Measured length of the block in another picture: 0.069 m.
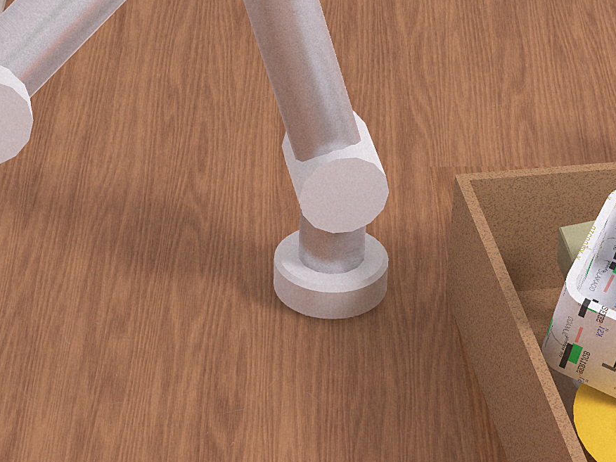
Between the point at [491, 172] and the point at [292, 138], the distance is 0.17 m.
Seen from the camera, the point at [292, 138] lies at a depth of 1.65 m.
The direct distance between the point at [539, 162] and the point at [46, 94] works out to 0.47 m.
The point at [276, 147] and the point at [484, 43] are 0.29 m apart.
